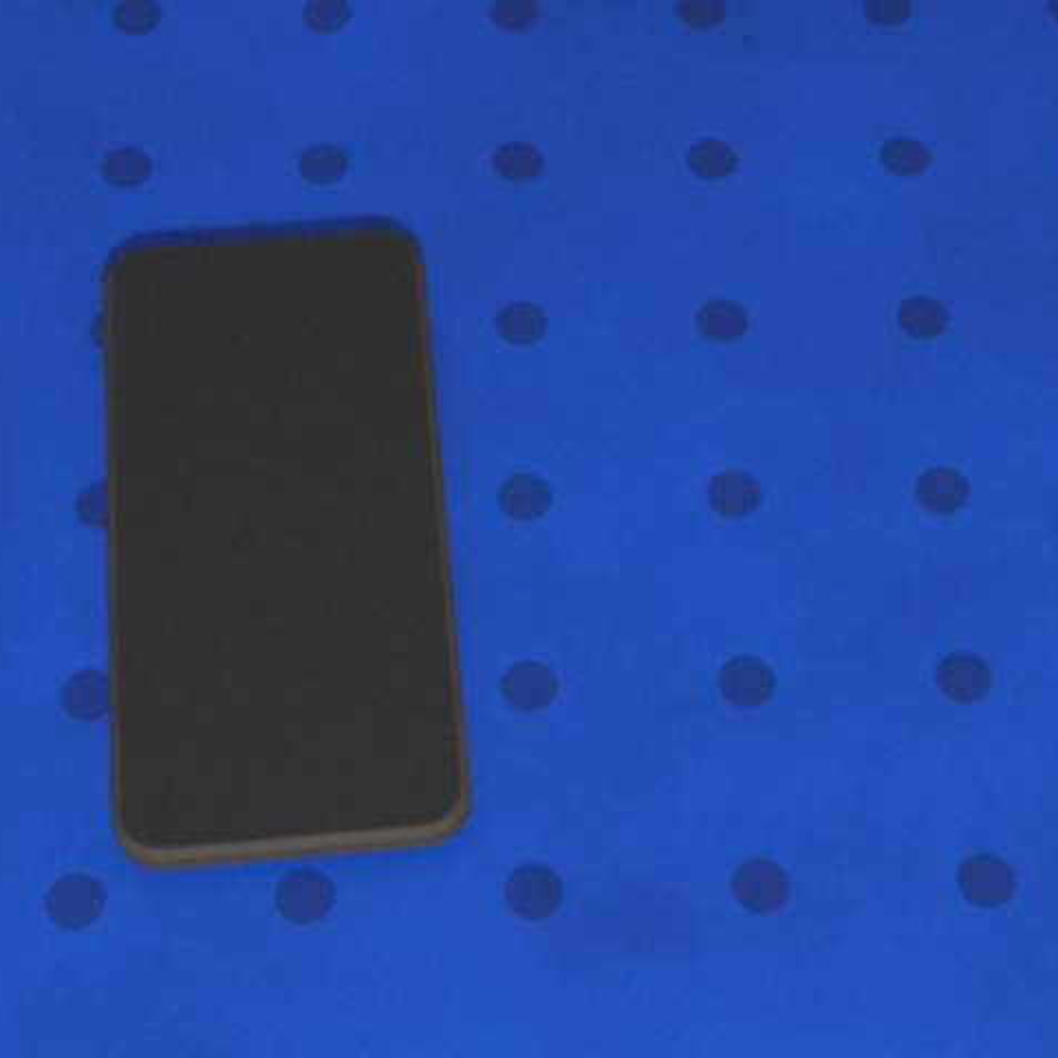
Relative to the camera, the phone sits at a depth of 53.7 centimetres.
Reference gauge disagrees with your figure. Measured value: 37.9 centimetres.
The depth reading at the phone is 37.9 centimetres.
